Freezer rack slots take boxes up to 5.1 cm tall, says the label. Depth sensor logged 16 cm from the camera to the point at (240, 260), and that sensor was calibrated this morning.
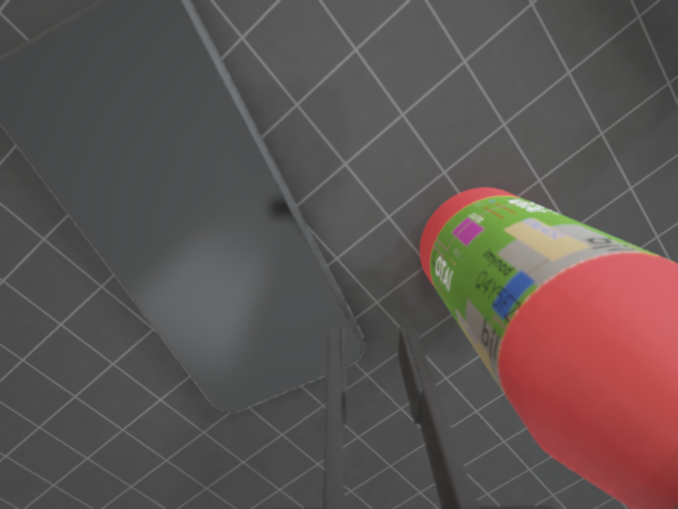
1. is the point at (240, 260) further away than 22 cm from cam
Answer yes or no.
no
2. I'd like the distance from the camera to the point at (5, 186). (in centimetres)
It's 15.4 cm away.
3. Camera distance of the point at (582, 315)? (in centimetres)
7.6 cm from the camera.
